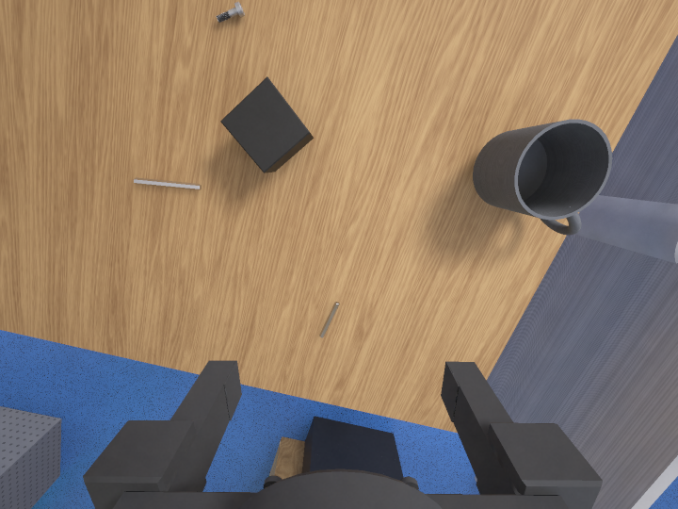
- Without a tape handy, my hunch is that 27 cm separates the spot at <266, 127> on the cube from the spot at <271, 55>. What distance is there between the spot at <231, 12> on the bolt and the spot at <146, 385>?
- Roughly 140 cm.
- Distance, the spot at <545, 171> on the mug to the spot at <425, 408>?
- Just about 36 cm.
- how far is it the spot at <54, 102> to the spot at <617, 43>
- Somewhere around 59 cm.
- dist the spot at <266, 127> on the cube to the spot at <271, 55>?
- ~10 cm
